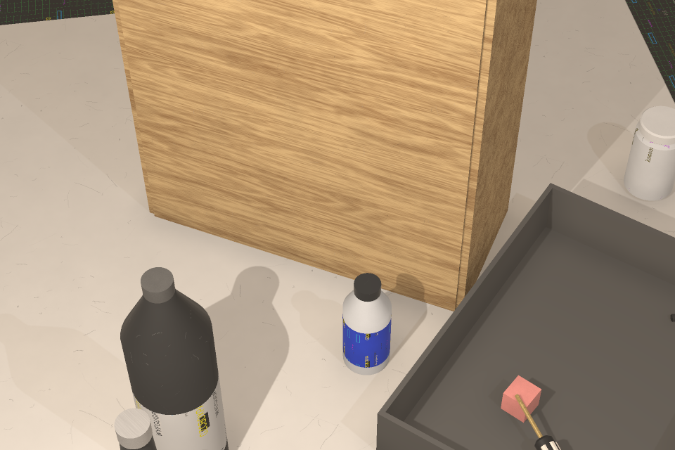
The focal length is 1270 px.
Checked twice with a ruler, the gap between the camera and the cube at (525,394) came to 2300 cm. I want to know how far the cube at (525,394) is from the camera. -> About 139.9 cm, going by the photo. Is 2300 cm a typo?
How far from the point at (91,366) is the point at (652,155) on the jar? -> 73 cm
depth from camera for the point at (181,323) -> 117.6 cm
